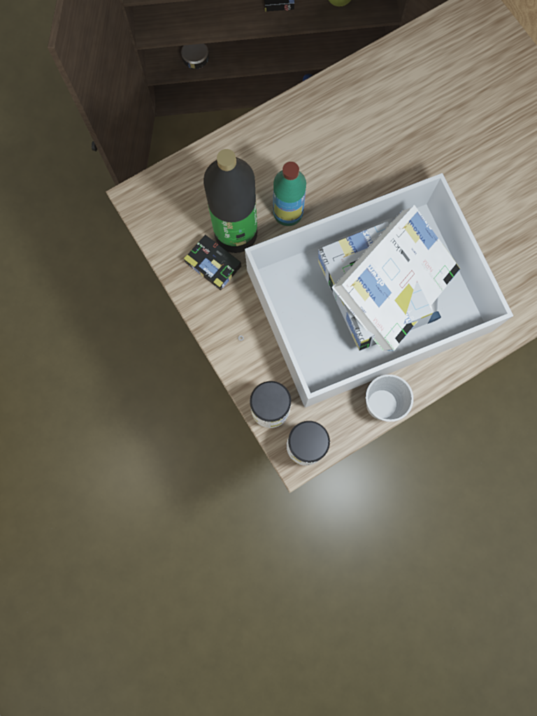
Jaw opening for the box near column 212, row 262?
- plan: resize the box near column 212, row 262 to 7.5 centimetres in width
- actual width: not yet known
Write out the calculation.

Distance from the camera ≈ 134.0 cm
Endpoints: (193, 247), (231, 277)
Size in the image = sqrt((231 - 193)^2 + (277 - 247)^2) = 48 px
Focal length ≈ 680 px
True size = distance from the camera * size in the image / focal length = 134.0 * 48 / 680 = 9.5 cm
